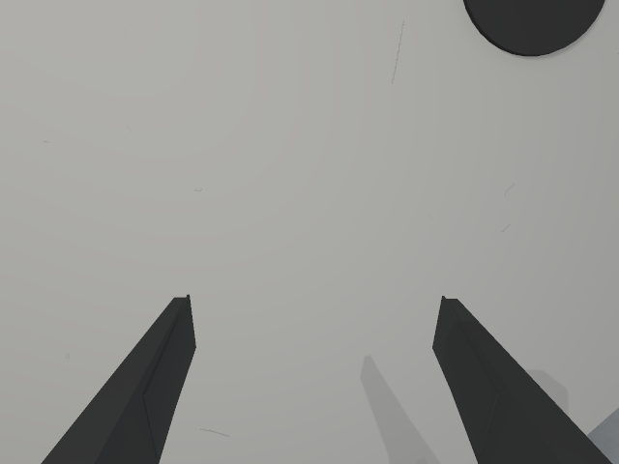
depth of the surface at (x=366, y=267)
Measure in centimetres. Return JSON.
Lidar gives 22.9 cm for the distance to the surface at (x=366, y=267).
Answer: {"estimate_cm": 22.9}
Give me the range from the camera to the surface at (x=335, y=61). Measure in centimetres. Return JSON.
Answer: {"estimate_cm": 21.2}
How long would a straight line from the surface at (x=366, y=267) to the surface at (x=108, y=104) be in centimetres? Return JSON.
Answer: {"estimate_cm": 16}
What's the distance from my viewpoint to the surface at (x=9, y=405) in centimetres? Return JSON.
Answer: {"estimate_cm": 22}
